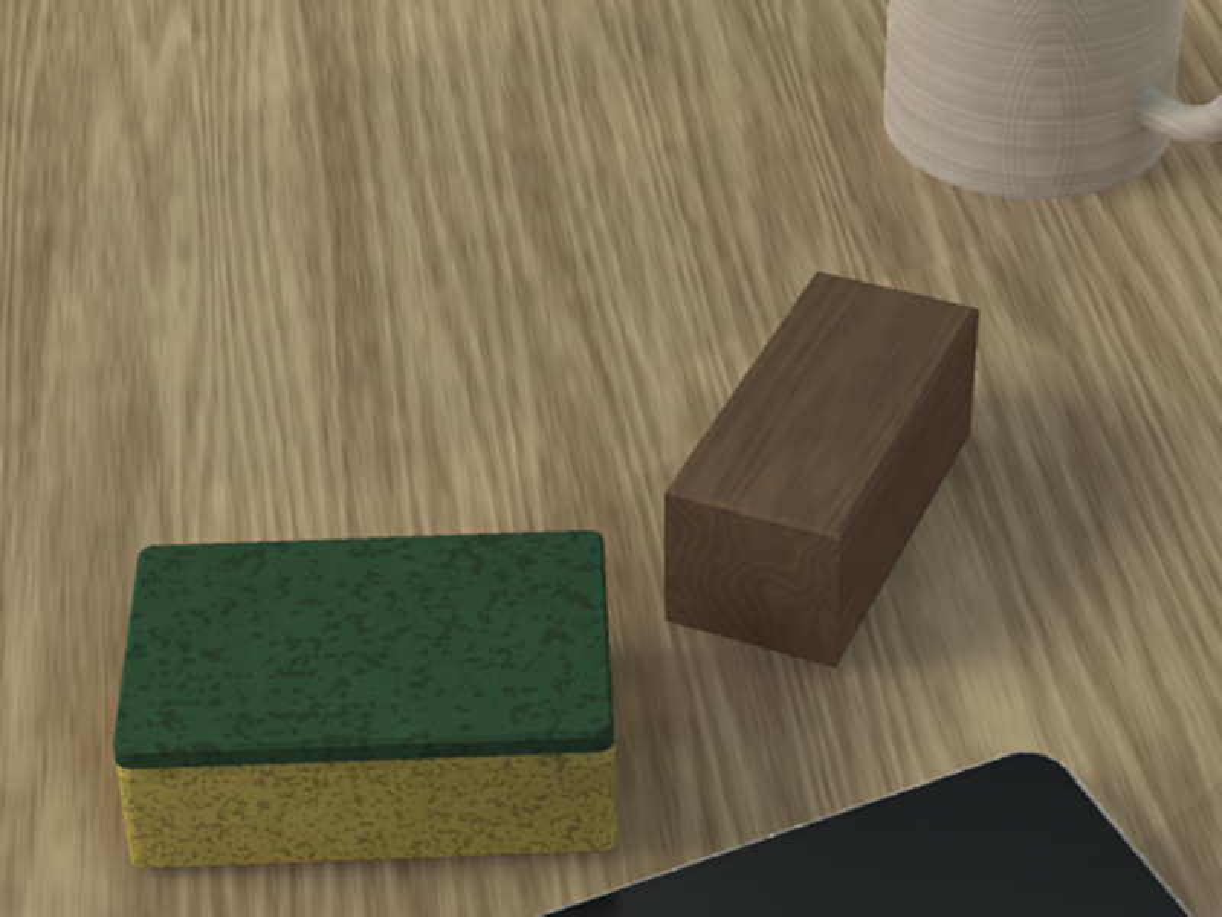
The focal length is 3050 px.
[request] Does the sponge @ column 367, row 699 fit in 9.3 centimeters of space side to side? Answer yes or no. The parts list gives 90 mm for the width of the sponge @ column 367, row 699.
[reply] Yes.
